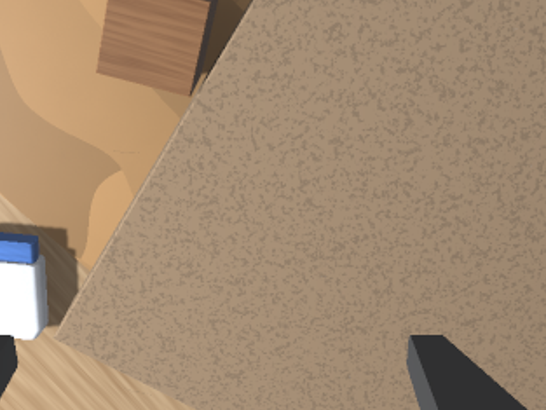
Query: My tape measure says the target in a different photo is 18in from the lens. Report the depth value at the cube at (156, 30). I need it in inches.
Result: 8.4
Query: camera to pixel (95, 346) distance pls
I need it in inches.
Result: 10.6
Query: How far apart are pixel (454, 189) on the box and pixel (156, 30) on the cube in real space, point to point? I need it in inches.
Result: 4.7
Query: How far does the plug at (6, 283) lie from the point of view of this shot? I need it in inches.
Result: 11.1
